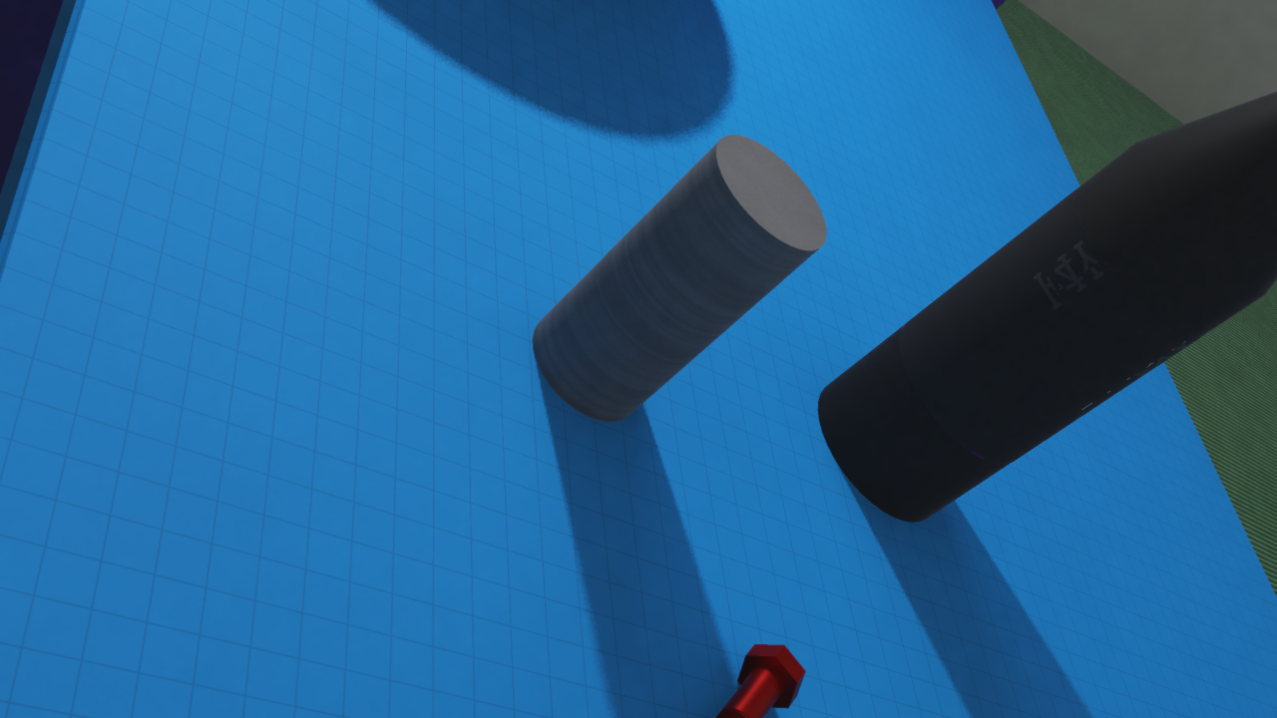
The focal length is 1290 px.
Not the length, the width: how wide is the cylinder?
0.038 meters
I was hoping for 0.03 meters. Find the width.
0.038 meters
